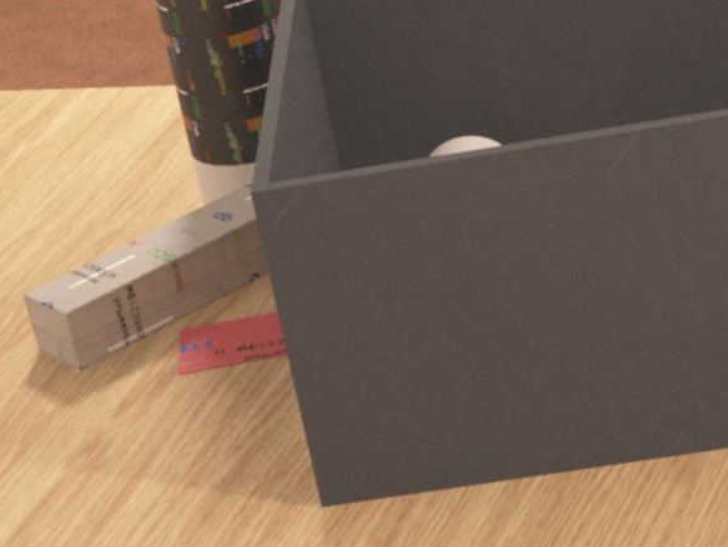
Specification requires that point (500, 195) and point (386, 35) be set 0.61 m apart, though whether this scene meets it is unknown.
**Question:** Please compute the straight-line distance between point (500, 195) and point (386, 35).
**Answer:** ~0.3 m

